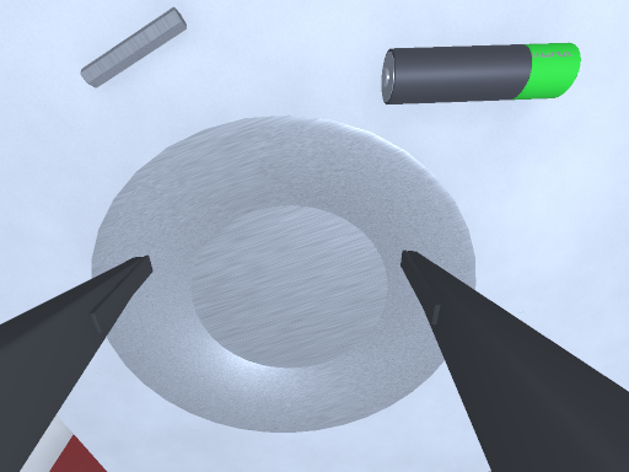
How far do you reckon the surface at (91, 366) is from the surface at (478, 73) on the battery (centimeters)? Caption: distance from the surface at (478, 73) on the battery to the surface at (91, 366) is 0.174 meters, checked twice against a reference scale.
That's given as 17.4cm.
